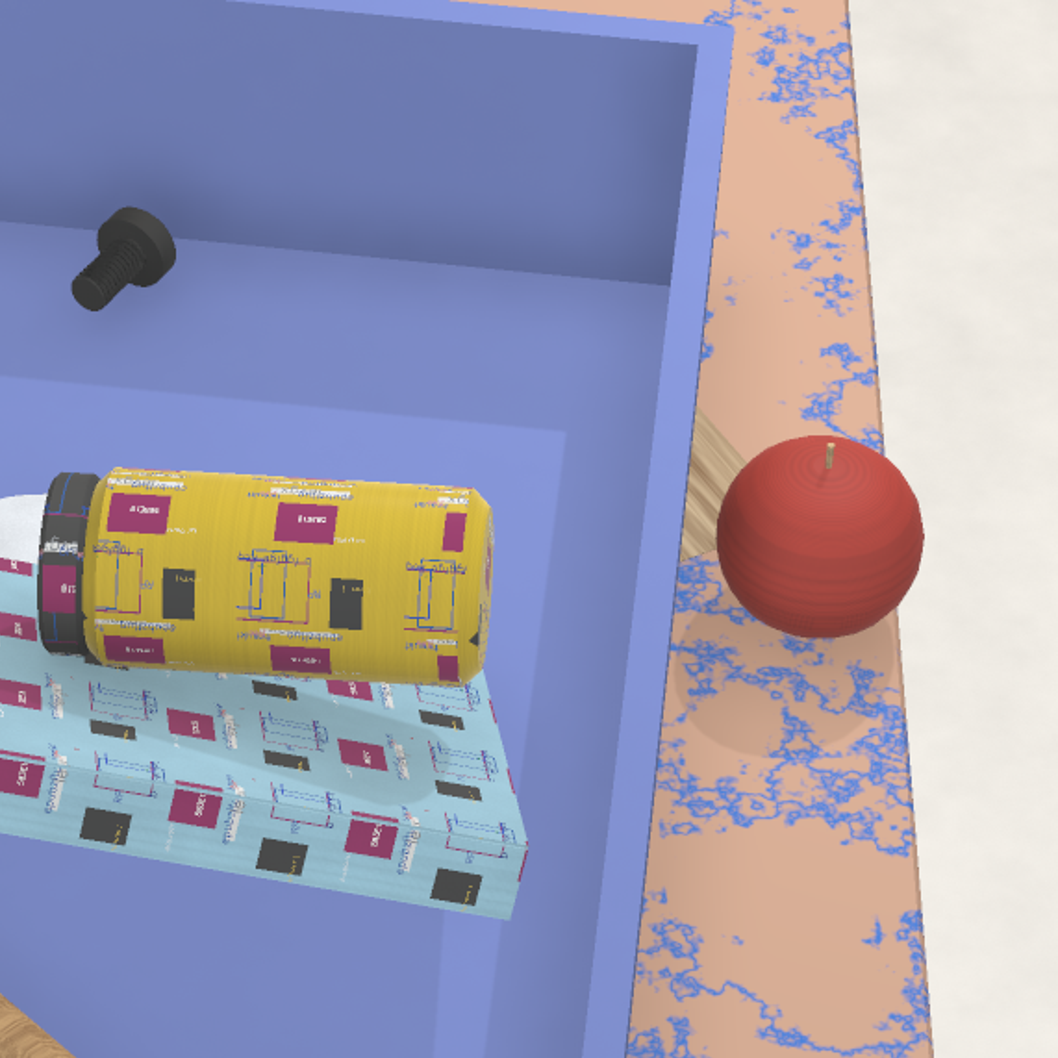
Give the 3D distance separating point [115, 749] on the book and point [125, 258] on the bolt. about 0.36m
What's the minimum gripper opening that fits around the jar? about 0.07m
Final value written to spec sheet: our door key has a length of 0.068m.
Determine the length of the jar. about 0.15m
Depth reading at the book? about 1.75m
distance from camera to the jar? about 1.77m
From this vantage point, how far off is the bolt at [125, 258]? about 2.06m
